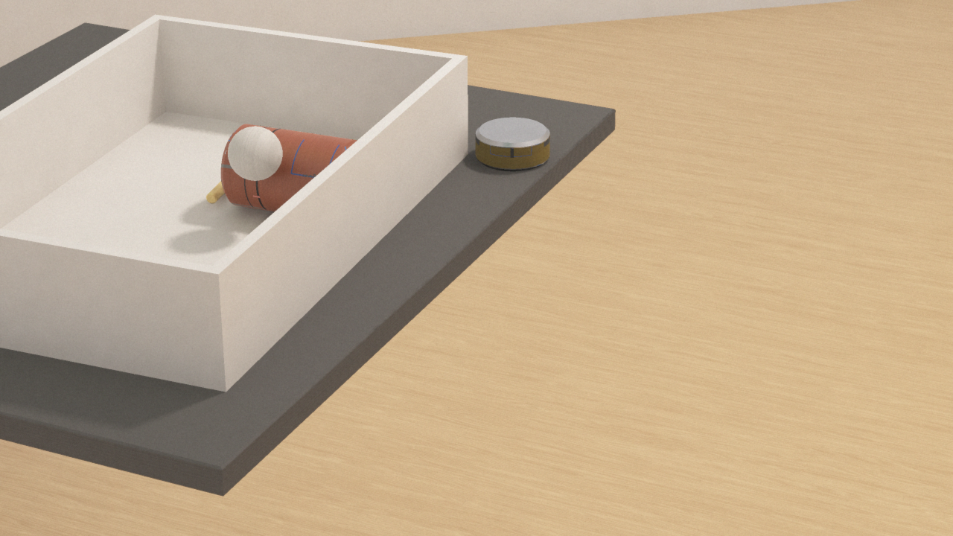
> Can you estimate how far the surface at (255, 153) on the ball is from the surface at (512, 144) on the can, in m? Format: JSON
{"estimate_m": 0.33}
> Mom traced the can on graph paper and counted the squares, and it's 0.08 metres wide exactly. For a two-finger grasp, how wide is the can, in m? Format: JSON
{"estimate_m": 0.08}
